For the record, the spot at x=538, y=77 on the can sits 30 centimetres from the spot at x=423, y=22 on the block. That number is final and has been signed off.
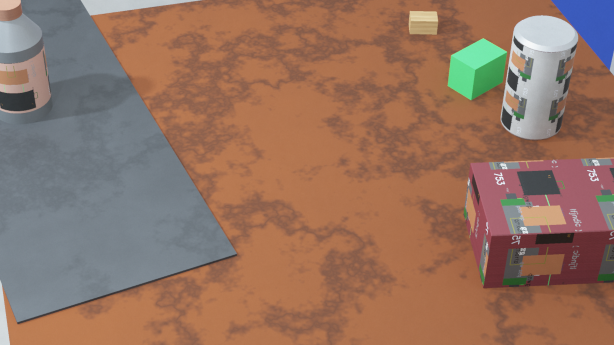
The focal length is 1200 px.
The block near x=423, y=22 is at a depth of 179.6 centimetres.
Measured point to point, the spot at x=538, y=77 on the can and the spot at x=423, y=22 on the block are 30 centimetres apart.
